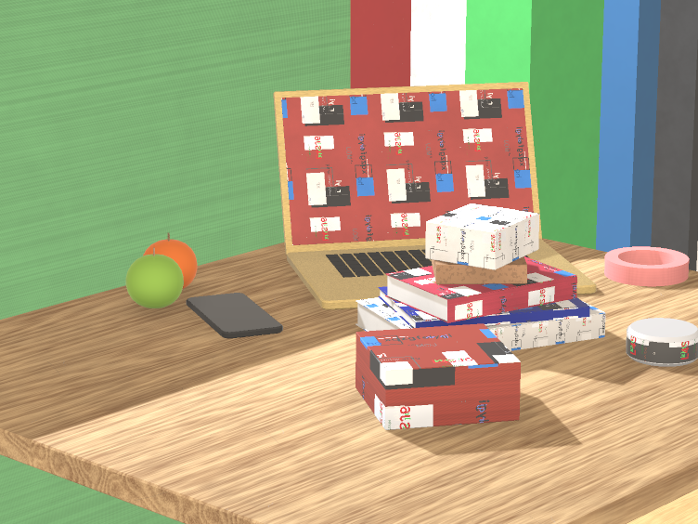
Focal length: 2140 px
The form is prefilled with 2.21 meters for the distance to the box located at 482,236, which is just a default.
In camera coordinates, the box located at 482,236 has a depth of 2.49 meters.
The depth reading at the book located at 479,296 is 2.48 meters.
